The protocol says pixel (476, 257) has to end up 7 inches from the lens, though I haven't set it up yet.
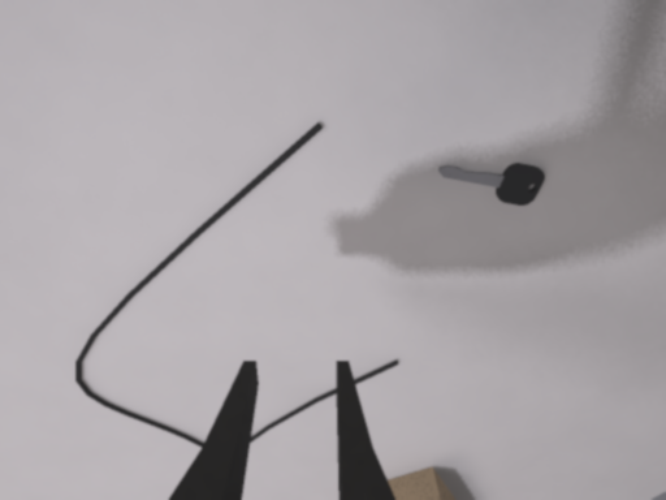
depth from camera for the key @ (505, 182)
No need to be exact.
8 inches.
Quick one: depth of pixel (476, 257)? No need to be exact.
9 inches.
